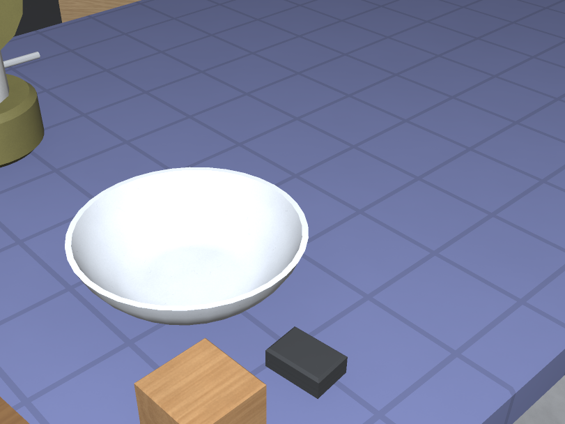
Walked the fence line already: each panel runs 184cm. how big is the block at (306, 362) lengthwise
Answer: around 3.1cm
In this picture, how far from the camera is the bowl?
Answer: 40.7cm or so.
